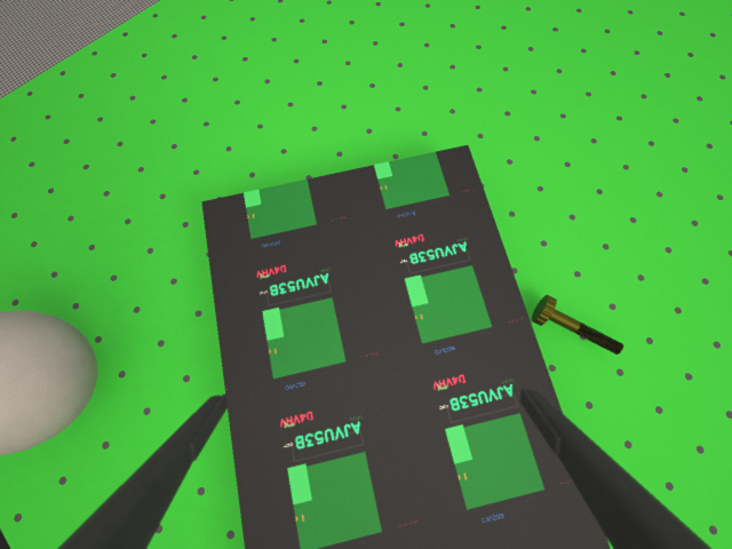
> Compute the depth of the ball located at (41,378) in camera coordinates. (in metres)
about 0.189 metres
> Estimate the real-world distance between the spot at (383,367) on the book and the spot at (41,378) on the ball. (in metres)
about 0.168 metres
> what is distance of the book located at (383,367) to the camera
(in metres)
about 0.21 metres
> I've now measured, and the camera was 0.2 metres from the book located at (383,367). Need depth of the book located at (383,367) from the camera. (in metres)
0.2 metres
